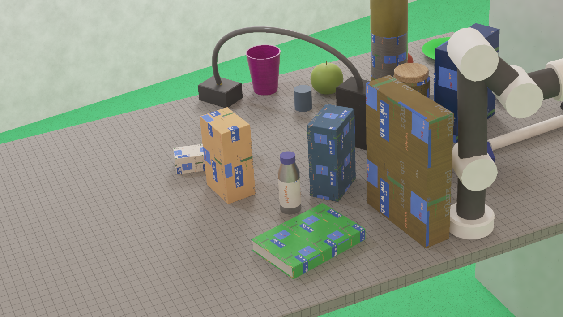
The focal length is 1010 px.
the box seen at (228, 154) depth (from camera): 2.01 m
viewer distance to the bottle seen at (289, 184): 1.98 m
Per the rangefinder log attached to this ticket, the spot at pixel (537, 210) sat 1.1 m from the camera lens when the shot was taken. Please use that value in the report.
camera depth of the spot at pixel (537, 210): 1.1 m
